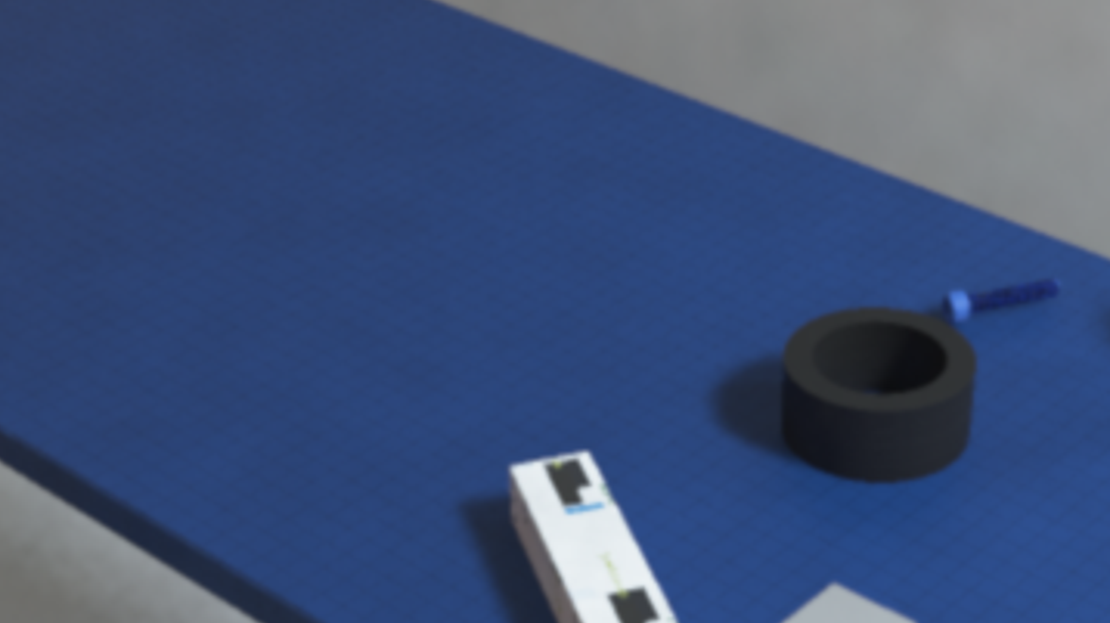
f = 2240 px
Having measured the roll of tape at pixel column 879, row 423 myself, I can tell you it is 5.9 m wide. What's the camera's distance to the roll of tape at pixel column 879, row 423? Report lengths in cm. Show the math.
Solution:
5.9 m can't be right, so I'll go by the picture.
Actual size: about 10.3 cm
Edges: (782, 395), (972, 395)
Size in pixels = 972 - 782 = 190 px
Distance = focal length * actual size / size in pixels = 2240 * 10.3 / 190 = 121.4 cm
